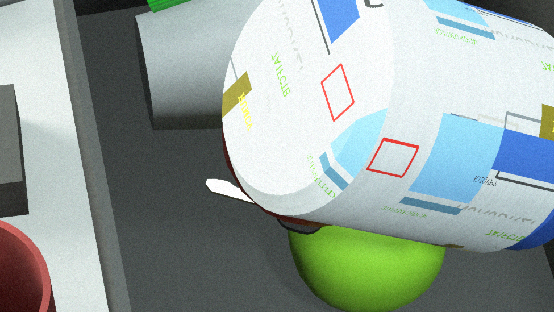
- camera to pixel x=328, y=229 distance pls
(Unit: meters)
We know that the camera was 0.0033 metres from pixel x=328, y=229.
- That 0.0033 metres doesn't fit this picture. I'd estimate 0.768 metres.
